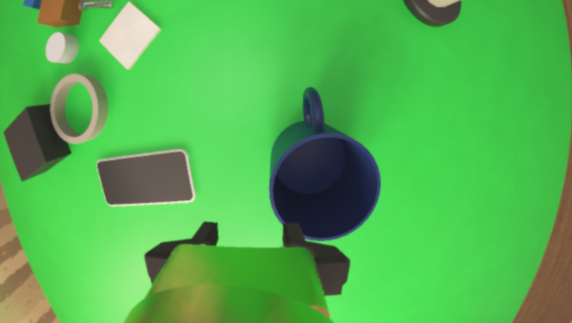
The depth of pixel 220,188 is 321 mm.
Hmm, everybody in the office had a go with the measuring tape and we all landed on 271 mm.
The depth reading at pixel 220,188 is 271 mm.
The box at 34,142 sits 199 mm from the camera.
